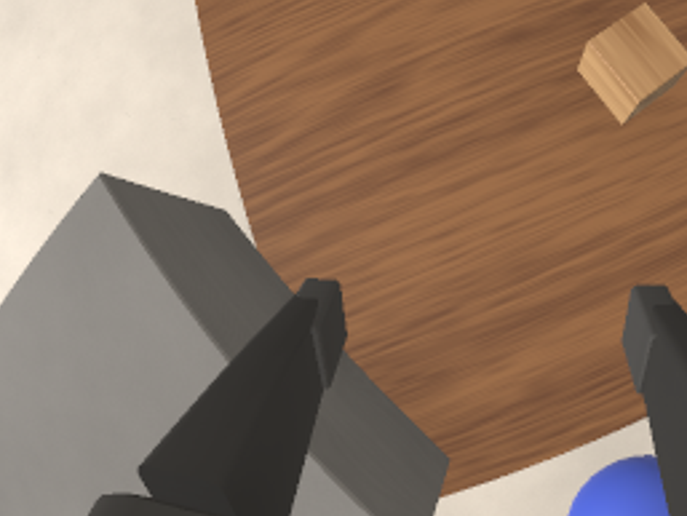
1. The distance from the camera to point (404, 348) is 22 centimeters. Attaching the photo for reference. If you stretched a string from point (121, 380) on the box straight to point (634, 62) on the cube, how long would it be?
20 centimeters.
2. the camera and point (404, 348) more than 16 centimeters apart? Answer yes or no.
Yes.
